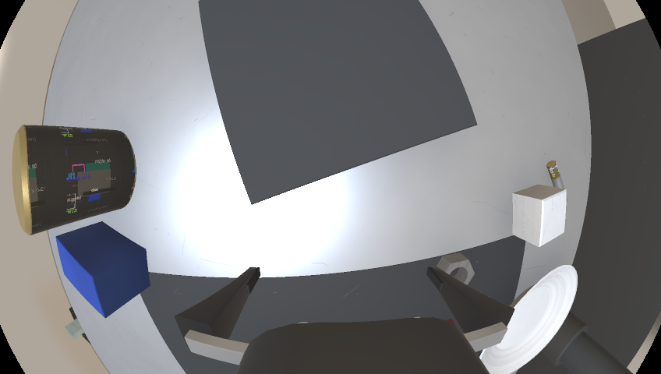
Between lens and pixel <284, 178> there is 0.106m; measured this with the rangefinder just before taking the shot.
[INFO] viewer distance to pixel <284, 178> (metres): 0.106
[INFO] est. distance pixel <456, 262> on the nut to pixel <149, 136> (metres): 0.252
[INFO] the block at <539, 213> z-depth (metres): 0.104
